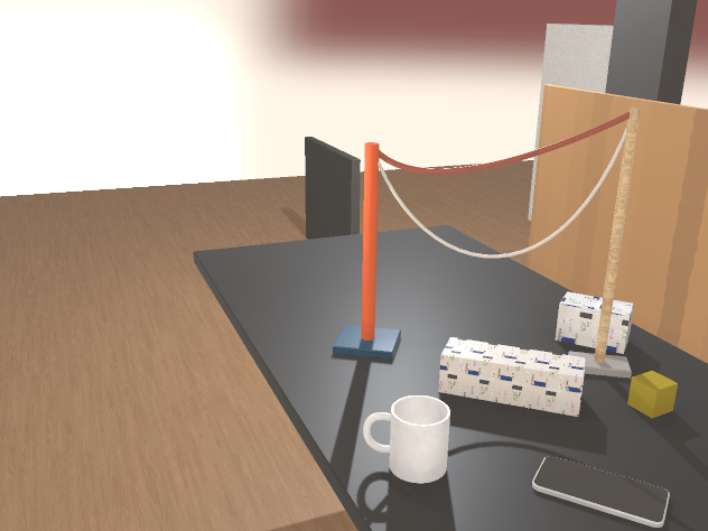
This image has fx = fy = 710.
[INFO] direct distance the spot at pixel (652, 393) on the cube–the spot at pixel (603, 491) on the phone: 24 centimeters
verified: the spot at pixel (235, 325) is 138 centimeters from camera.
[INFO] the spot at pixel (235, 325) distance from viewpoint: 138 centimeters
